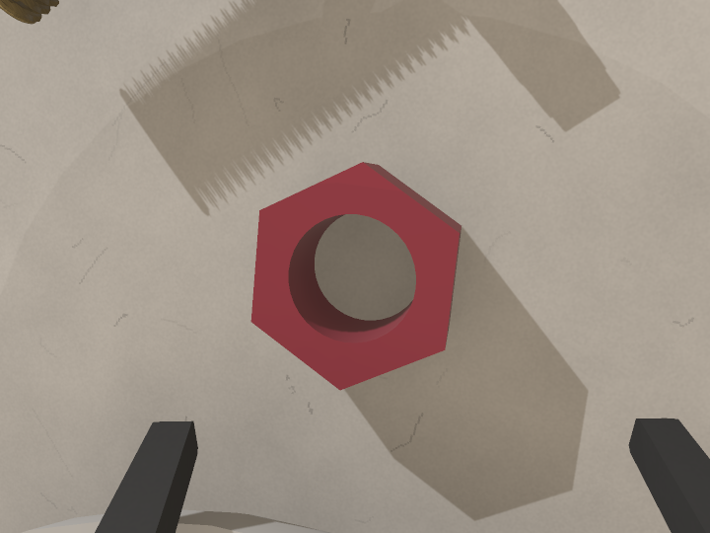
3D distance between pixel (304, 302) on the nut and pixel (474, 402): 45 mm
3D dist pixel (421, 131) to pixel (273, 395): 69 mm
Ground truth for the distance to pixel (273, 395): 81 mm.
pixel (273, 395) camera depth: 81 mm
